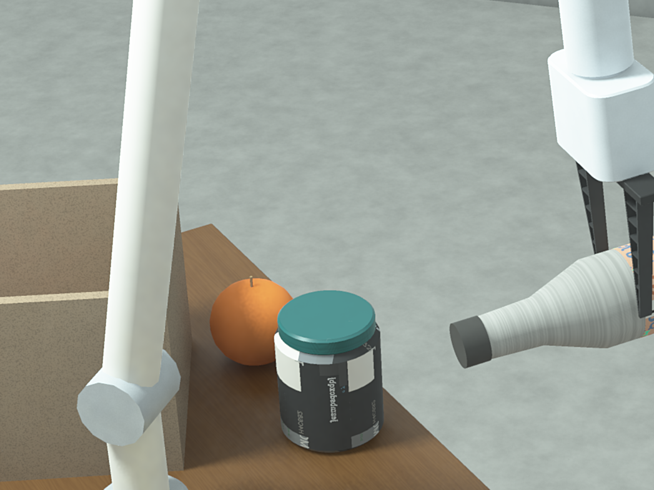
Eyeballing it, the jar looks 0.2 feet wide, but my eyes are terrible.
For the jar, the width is 0.3 feet.
